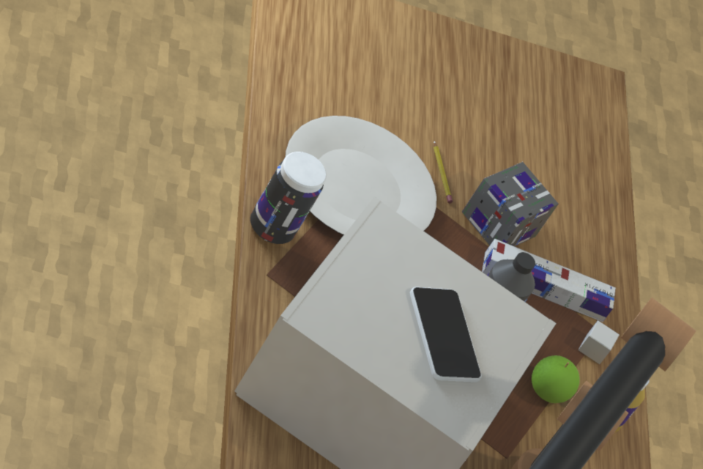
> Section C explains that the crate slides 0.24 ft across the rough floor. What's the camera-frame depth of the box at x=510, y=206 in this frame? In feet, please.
about 12.4 ft
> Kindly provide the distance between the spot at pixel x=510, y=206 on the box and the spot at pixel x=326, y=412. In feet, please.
about 1.8 ft
